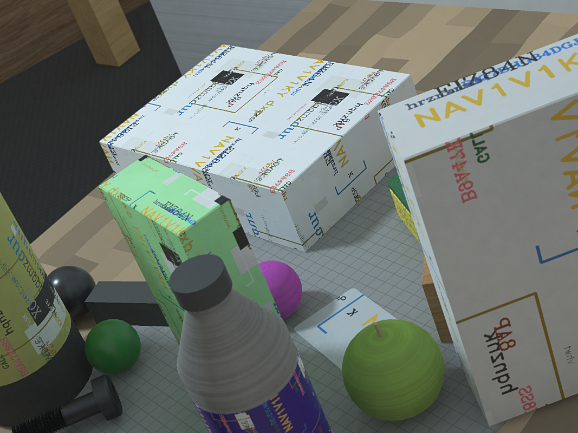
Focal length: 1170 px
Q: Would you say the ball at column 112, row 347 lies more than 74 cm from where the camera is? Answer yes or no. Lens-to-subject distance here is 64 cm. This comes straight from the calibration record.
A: no
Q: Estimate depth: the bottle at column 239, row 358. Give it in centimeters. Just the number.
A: 47
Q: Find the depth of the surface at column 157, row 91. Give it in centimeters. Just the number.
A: 232
